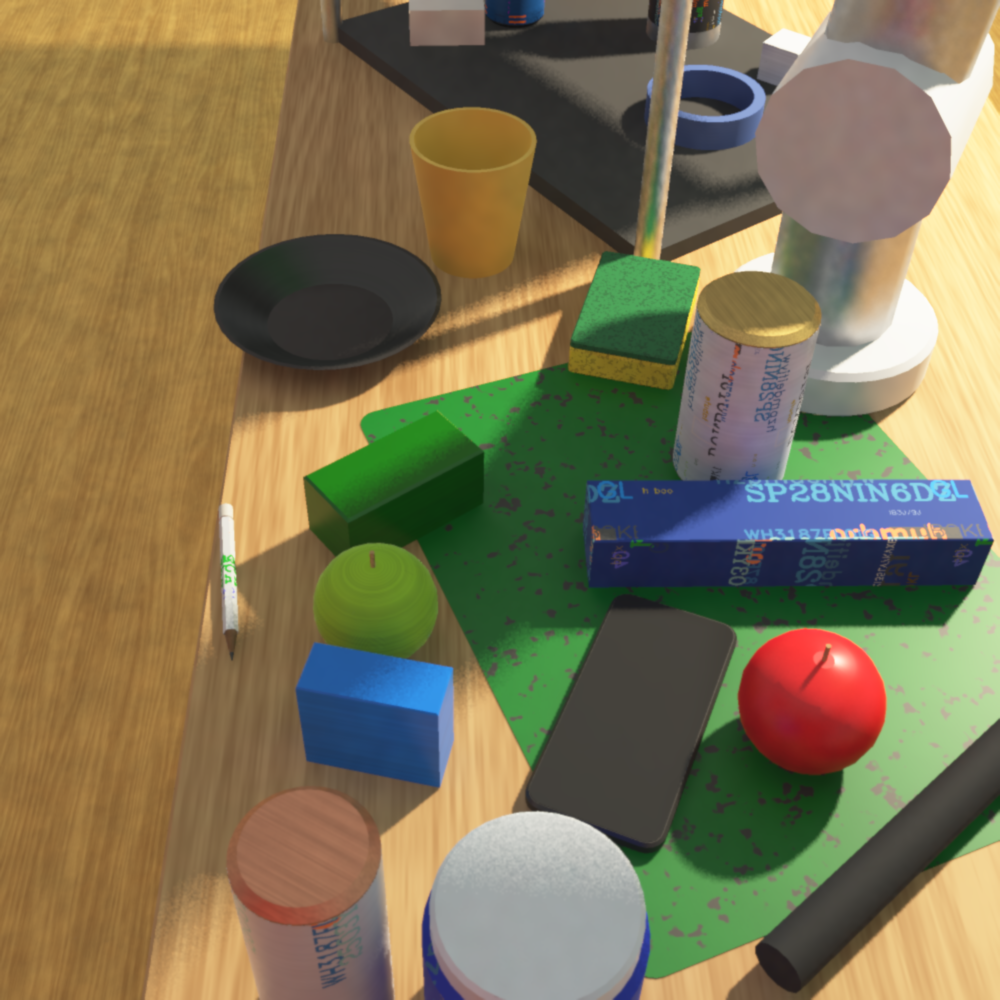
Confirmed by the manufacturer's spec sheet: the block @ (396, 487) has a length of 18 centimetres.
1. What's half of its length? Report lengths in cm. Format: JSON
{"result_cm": 9}
